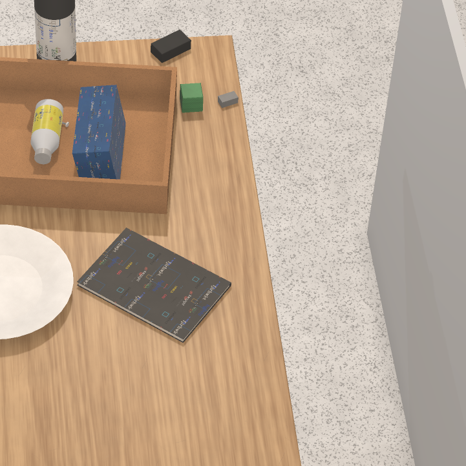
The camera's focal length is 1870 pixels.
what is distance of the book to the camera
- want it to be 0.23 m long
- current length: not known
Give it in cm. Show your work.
Real size: about 22.1 cm
Edges: (101, 255), (207, 313)
Apparent size = sqrt((207 - 101)^2 + (313 - 255)^2) = 121 px
Distance from the camera = focal length * real size / apparent size = 1870 * 22.1 / 121 = 341.5 cm
